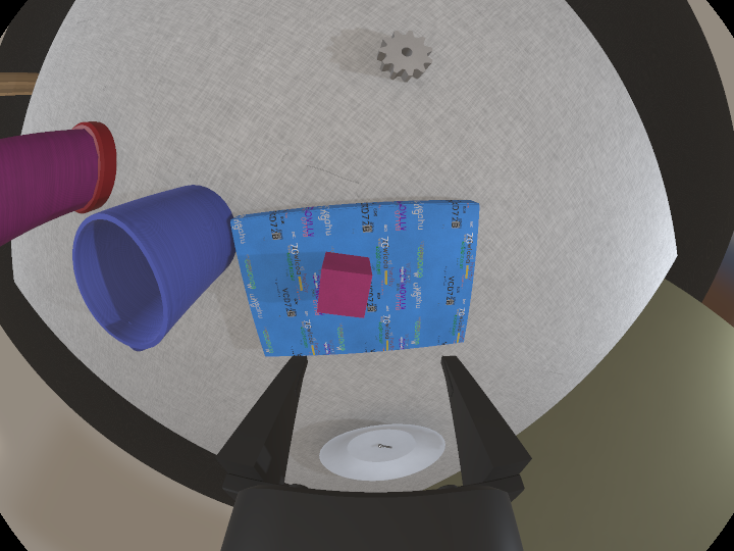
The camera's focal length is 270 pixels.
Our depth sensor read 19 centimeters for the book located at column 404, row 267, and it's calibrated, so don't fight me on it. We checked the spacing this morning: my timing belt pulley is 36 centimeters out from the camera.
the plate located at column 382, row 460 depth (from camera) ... 32 centimeters
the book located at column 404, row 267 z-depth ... 19 centimeters
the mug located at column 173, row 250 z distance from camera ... 11 centimeters
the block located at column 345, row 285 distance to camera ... 16 centimeters
